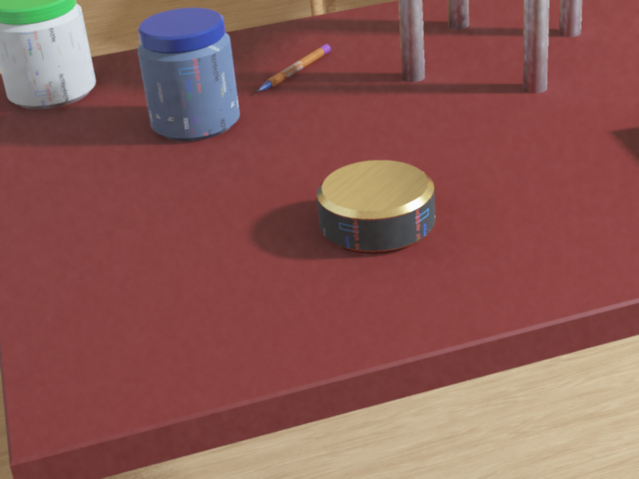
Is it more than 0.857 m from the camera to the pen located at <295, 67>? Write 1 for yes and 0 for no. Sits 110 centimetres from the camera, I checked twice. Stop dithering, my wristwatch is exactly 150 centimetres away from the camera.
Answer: 1
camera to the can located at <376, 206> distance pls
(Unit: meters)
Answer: around 0.787 m
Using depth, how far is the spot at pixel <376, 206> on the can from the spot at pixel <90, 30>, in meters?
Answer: around 2.688 m
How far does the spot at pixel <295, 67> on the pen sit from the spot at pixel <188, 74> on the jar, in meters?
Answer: around 0.177 m
